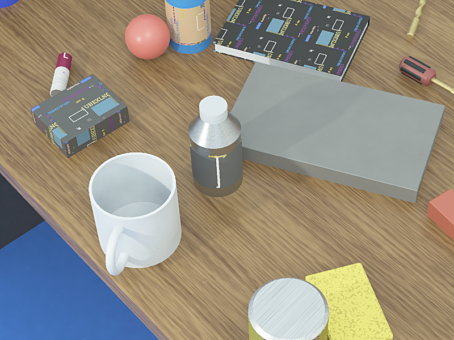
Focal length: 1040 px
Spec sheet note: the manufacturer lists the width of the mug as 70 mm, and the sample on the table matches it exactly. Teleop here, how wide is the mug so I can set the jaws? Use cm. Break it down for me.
Real span = 7.0 cm, as given
So the width is 7.0 cm.
